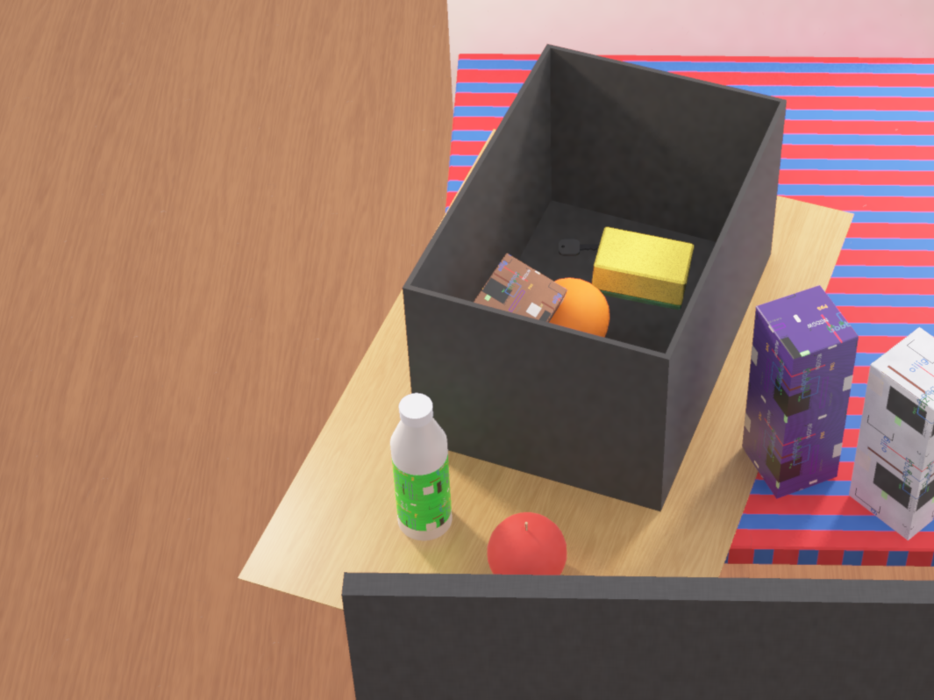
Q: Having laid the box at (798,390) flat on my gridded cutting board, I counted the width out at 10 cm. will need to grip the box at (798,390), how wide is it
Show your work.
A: Real span = 10.0 cm (from the question)
No estimate is needed, so the answer is 10.0 cm.
